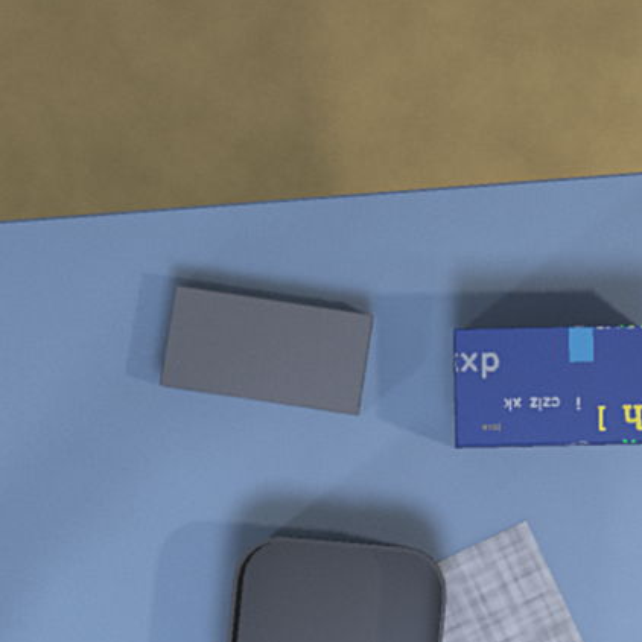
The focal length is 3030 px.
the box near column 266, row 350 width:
6 centimeters
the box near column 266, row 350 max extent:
12 centimeters
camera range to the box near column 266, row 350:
176 centimeters
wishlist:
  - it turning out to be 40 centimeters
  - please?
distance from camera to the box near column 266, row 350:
176 centimeters
